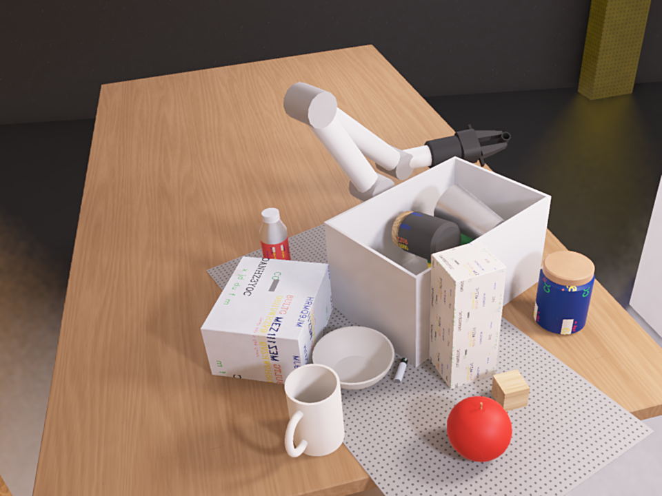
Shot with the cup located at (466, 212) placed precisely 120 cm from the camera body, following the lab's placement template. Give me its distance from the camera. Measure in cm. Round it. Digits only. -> 120
